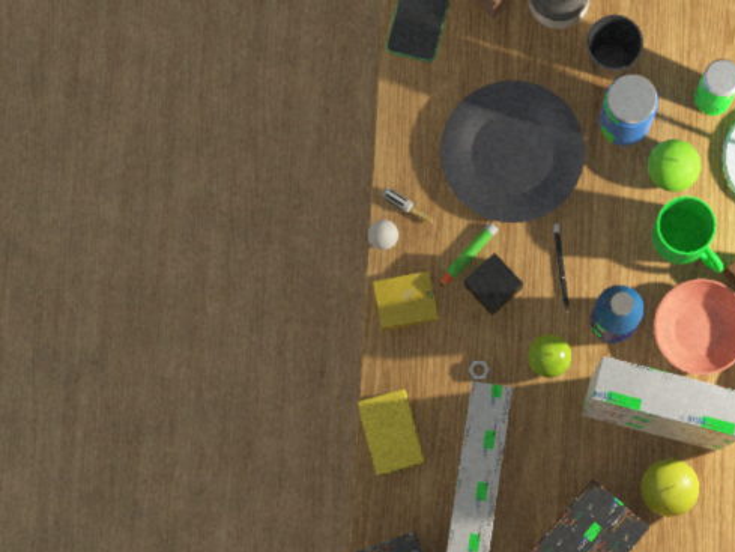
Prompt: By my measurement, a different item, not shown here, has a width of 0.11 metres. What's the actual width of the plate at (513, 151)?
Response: 0.2 metres.

